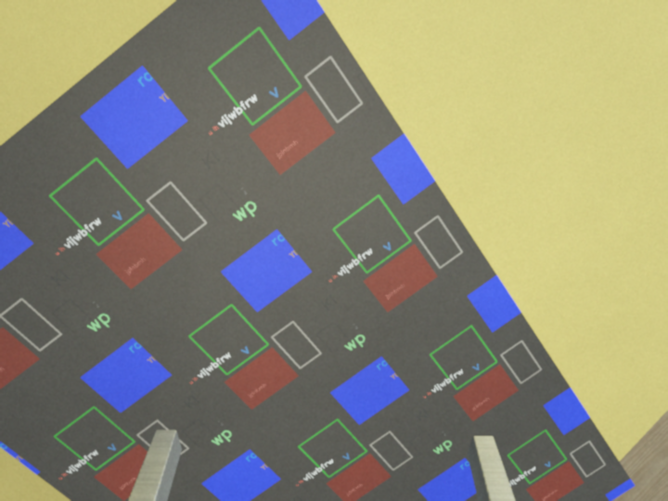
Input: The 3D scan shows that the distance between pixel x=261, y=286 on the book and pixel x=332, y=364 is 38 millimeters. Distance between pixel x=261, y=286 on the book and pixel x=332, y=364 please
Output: 38 millimeters
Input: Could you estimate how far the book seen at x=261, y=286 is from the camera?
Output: ~155 millimeters
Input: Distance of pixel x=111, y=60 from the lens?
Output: ~130 millimeters
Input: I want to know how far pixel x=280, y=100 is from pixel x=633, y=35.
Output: ~128 millimeters
